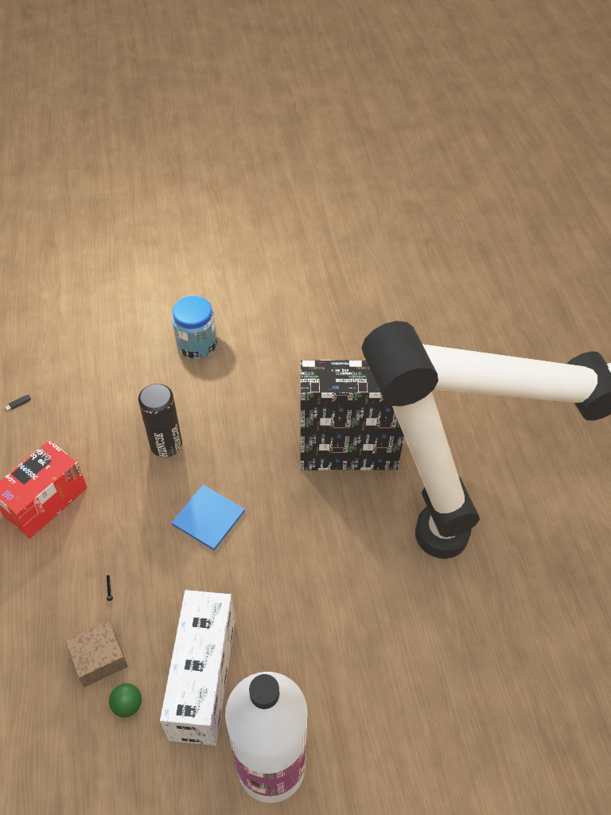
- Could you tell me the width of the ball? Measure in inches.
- 1.6 inches
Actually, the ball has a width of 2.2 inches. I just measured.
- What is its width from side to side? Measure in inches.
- 2.2 inches
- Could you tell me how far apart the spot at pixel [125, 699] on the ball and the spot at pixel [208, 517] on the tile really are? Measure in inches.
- 16.2 inches
